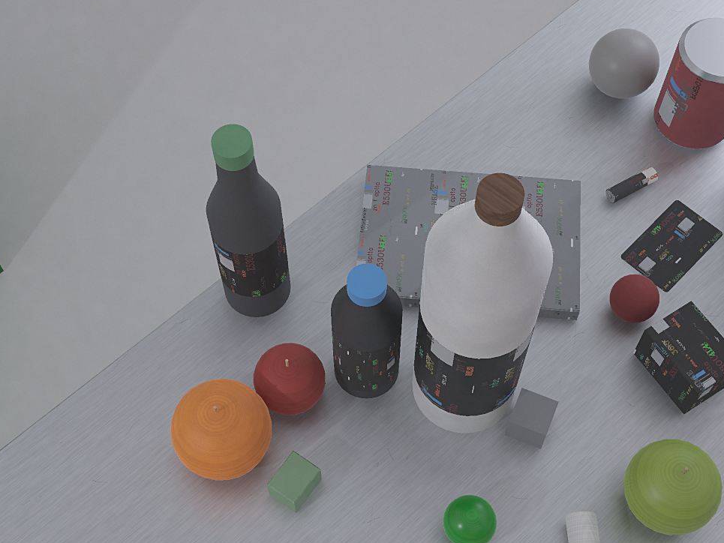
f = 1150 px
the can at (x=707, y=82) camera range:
1025 mm.
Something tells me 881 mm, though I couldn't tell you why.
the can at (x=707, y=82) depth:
1025 mm.
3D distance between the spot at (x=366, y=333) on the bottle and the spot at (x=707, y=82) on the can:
394 mm.
